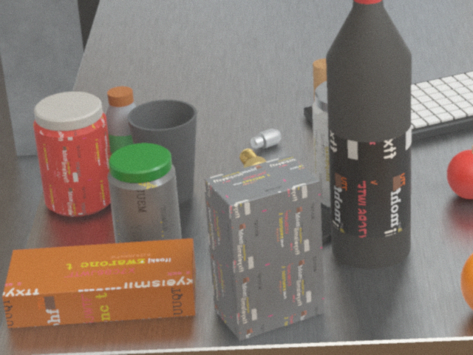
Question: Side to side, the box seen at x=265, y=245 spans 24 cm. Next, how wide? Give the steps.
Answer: True span ≈ 24.0 cm (from the question)
Answer: 24.0 cm
